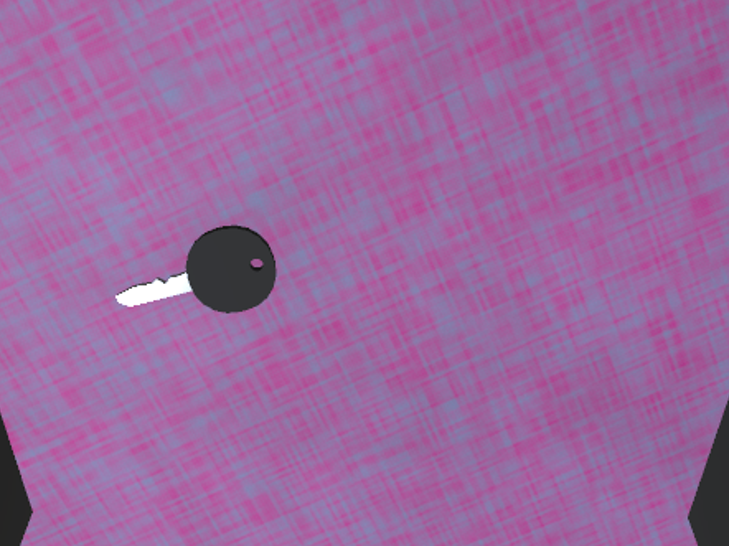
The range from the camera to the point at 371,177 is 27.6 cm.
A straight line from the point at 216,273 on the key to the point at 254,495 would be 8.4 cm long.
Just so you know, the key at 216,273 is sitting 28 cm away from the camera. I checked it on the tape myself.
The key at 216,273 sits 28 cm from the camera.
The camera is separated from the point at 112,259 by 28 cm.
